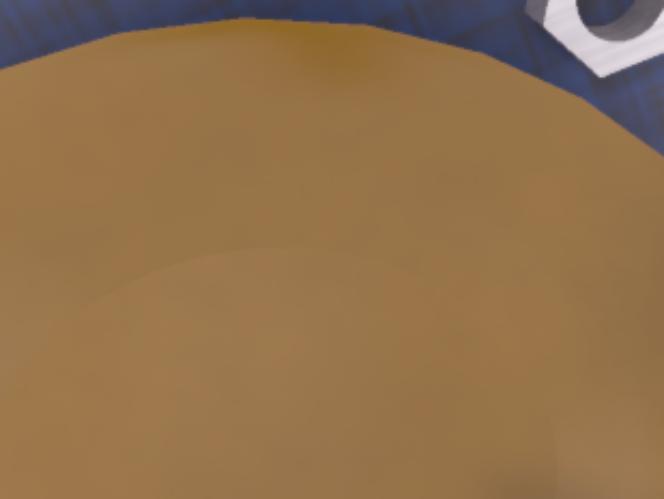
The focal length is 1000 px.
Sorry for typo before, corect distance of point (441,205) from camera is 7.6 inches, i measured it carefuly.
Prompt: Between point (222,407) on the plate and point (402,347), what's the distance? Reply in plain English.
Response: The Euclidean distance from point (222,407) on the plate to point (402,347) measures 1.6 inches.

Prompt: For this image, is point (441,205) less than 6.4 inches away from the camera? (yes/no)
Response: No

